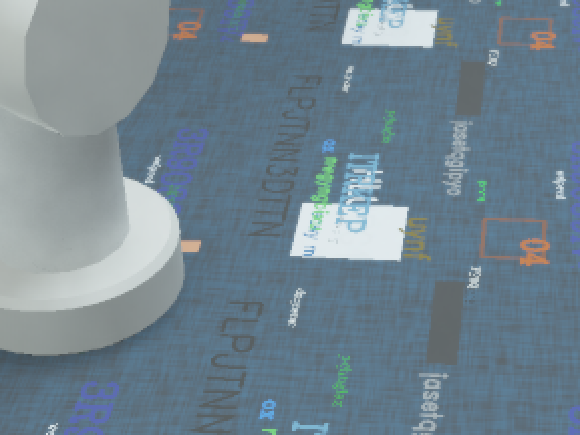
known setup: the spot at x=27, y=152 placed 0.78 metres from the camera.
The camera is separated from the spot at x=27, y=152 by 0.78 metres.
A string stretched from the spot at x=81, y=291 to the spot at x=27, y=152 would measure 0.076 metres.
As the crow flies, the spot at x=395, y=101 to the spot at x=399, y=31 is 0.092 metres.
